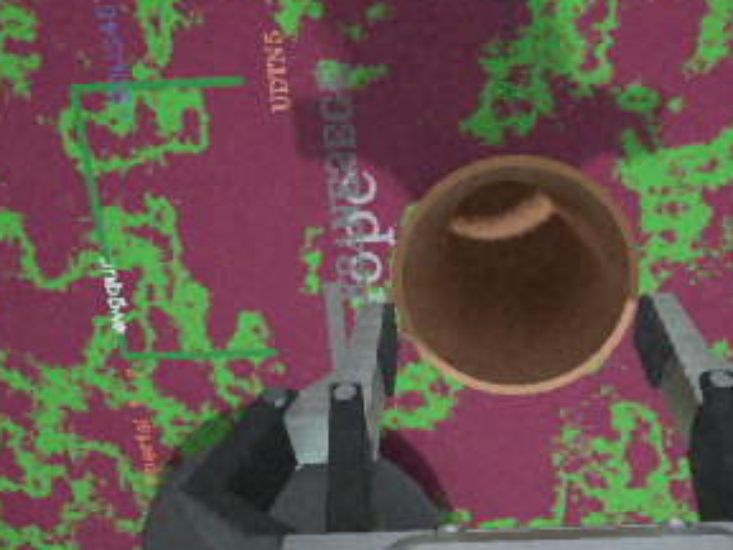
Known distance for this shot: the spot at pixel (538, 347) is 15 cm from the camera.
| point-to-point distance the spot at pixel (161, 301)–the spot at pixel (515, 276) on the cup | 12.8 cm. |
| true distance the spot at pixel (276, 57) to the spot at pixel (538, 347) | 12.4 cm. |
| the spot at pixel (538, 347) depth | 15 cm. |
